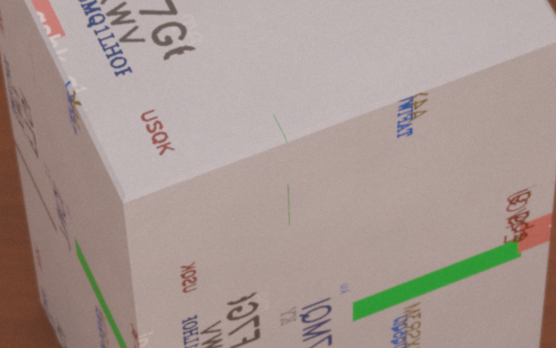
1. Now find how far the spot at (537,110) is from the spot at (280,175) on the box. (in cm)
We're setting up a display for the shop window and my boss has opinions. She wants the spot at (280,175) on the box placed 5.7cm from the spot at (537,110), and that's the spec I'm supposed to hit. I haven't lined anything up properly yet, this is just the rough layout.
4.7
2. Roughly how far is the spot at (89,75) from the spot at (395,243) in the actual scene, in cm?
6.6
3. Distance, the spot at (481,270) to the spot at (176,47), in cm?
8.1
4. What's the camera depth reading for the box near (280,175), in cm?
50.1
